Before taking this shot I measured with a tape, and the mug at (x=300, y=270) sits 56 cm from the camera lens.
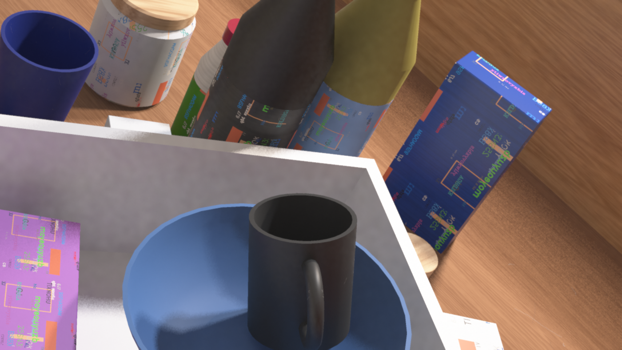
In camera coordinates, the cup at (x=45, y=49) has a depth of 77 cm.
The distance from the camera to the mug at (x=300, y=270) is 56 cm.
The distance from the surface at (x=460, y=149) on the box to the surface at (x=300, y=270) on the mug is 31.7 cm.
